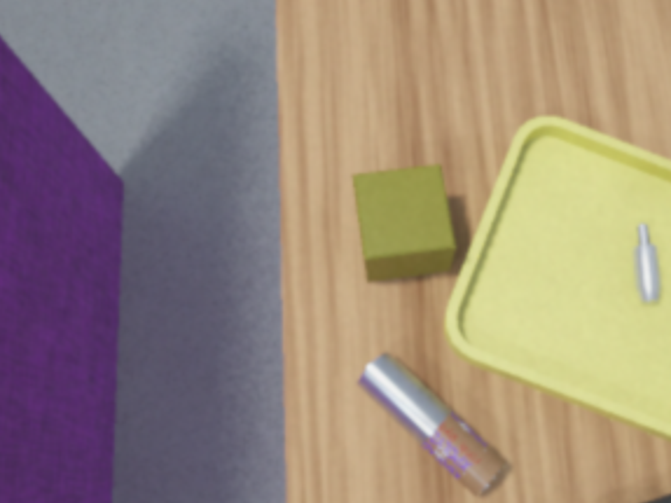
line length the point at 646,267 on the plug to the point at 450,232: 89 millimeters
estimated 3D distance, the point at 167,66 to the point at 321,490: 1172 millimeters
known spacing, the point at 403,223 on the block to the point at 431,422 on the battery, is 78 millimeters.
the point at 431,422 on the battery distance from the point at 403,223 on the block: 78 millimeters
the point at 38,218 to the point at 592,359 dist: 816 millimeters
